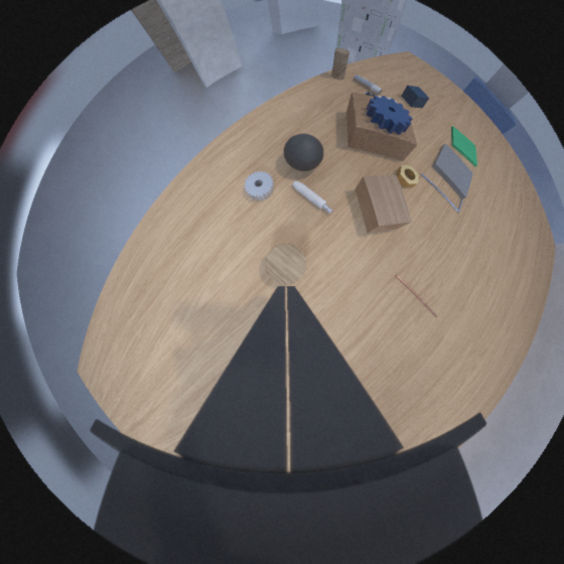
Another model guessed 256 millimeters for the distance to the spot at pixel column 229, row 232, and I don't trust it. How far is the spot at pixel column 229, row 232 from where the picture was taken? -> 201 millimeters
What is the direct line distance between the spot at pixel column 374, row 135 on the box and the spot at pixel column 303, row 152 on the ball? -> 89 millimeters
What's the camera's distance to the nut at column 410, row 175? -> 178 millimeters
